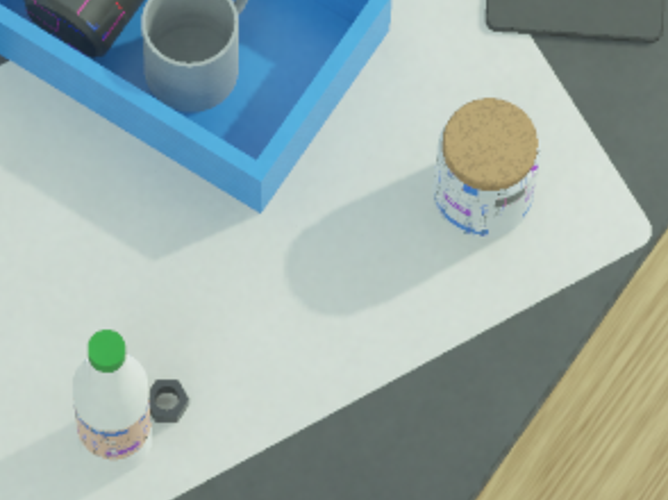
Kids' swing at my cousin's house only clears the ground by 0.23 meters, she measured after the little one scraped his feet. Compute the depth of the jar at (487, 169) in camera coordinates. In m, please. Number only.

3.46

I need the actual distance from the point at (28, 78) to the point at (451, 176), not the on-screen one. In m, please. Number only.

0.39

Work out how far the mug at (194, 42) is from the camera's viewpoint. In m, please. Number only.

3.61

